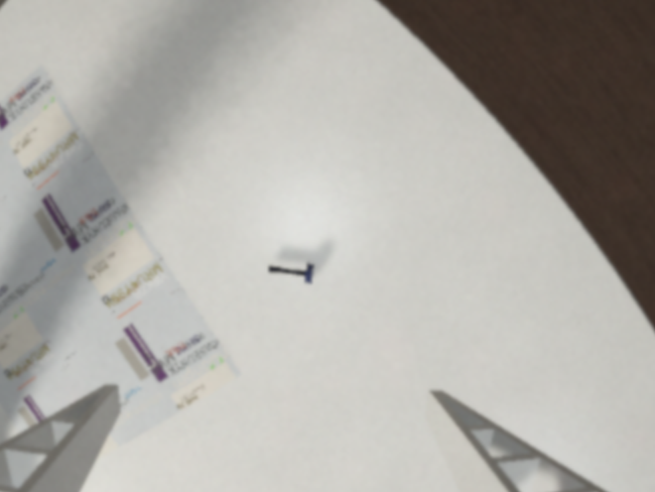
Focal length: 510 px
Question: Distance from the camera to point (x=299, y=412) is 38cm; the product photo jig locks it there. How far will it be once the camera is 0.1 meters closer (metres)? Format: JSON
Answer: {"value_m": 0.28}

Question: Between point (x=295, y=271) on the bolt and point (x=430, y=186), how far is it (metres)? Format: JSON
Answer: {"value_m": 0.116}

